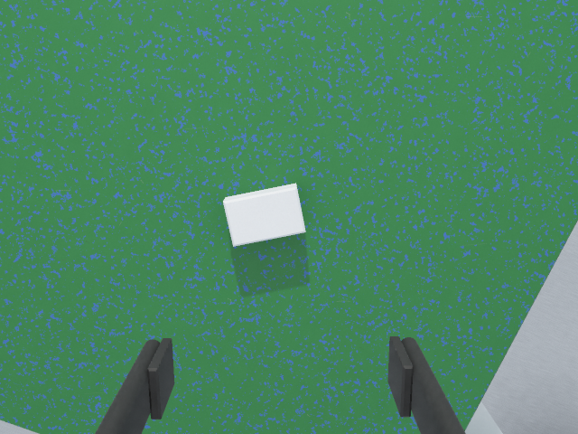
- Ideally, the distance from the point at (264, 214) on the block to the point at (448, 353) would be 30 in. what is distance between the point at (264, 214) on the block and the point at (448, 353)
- roughly 6.8 in
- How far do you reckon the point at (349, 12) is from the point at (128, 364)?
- roughly 11.4 in
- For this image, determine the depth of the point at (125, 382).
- roughly 4.2 in
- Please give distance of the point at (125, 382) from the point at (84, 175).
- roughly 11 in
